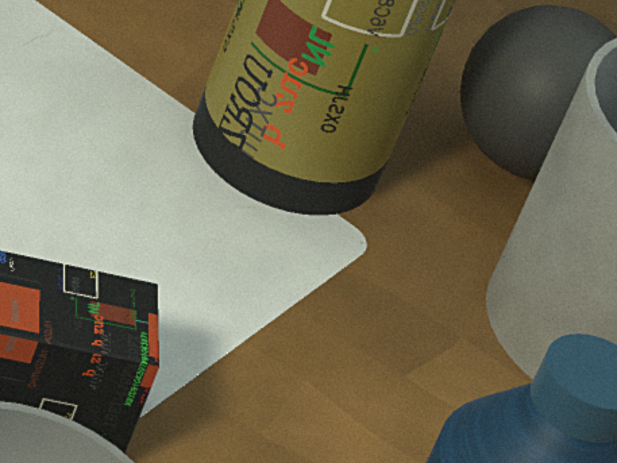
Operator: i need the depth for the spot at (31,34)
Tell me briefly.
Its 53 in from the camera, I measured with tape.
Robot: It's 53 in away.
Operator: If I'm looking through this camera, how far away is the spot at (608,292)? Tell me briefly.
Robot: 49.6 in.
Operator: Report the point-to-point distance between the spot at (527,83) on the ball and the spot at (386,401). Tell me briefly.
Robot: It comes to 5.4 in.
